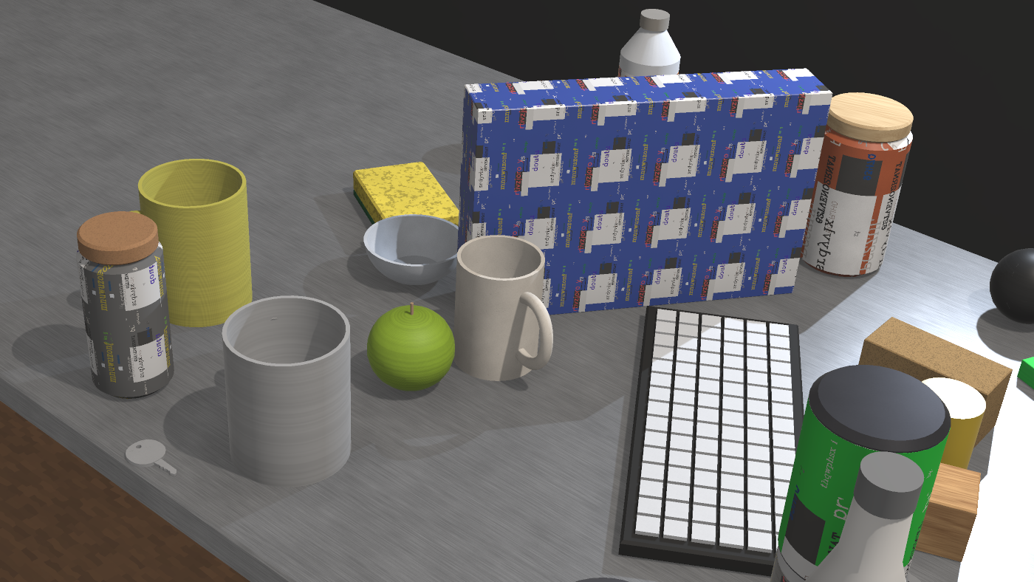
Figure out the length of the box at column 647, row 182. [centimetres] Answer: 30.6 cm
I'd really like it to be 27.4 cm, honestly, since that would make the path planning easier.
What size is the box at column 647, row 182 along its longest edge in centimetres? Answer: 30.6 cm
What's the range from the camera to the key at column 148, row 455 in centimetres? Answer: 97.1 cm
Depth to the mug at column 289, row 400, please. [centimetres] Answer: 91.5 cm
